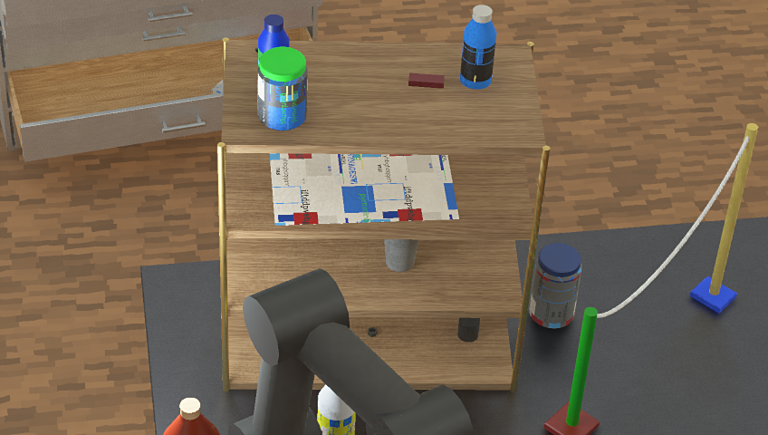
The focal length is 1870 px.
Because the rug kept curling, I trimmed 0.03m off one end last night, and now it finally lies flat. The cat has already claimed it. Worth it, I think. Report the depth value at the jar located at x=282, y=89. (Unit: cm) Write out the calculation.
Real size ≈ 12.6 cm
Endpoints: (282, 47), (282, 130)
Size in pixels = 130 - 47 = 83 px
Distance = focal length × real size / size in pixels = 1870 × 12.6 / 83 = 283.9 cm
